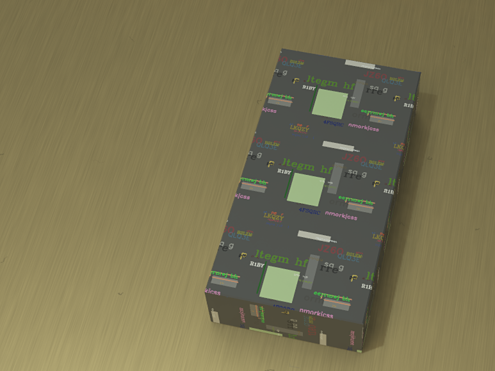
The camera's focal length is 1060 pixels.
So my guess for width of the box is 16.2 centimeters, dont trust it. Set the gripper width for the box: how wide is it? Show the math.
Distance from the camera ≈ 60.5 cm
Endpoints: (240, 179), (392, 214)
Size in pixels = sqrt((392 - 240)^2 + (214 - 179)^2) = 156 px
Real size = distance from the camera * size in pixels / focal length = 60.5 * 156 / 1060 = 8.9 cm
